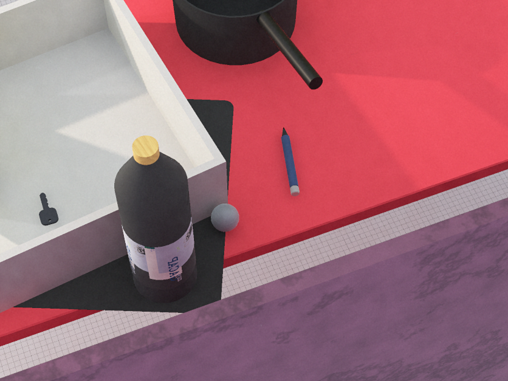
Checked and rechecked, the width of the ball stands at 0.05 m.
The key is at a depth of 1.94 m.
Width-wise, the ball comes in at 0.05 m.
